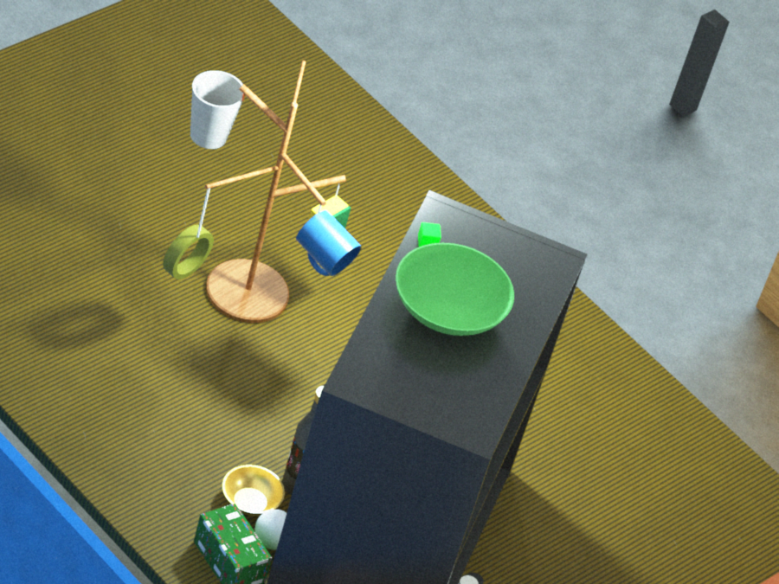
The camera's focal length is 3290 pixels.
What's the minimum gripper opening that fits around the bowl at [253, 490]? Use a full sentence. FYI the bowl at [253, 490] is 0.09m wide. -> The width of the bowl at [253, 490] is 0.09m.
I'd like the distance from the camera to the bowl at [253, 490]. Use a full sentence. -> The camera sees the bowl at [253, 490] at a depth of 5.4m.
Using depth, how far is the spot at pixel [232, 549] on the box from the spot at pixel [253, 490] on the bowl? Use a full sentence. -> The distance from the spot at pixel [232, 549] on the box to the spot at pixel [253, 490] on the bowl is 0.2m.
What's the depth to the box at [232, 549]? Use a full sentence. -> The camera depth at the box at [232, 549] is 5.22m.
